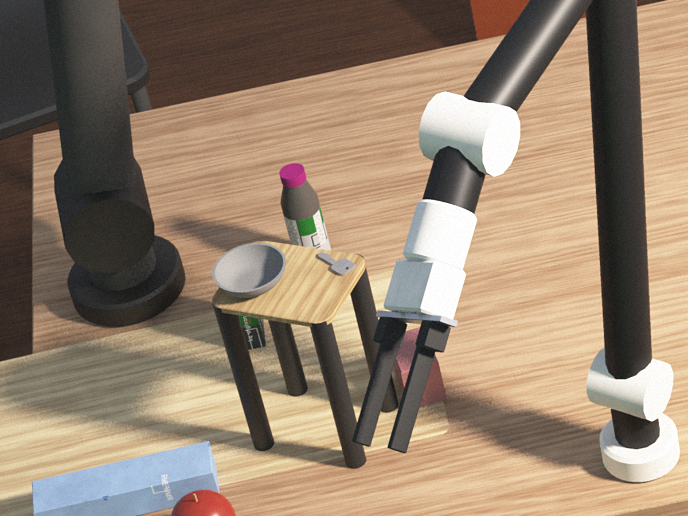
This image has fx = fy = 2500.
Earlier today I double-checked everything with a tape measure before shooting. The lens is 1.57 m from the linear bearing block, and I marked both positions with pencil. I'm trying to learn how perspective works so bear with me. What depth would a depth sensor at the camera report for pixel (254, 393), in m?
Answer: Seen from the camera, pixel (254, 393) lies at a depth of 2.73 m.
